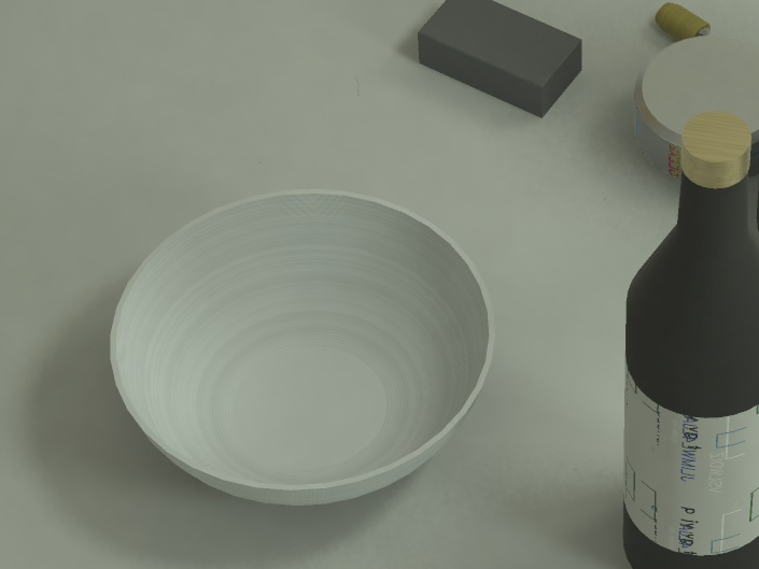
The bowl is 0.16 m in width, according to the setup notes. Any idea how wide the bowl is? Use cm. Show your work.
Actual size ≈ 16.0 cm (as stated)
Answer: 16.0 cm
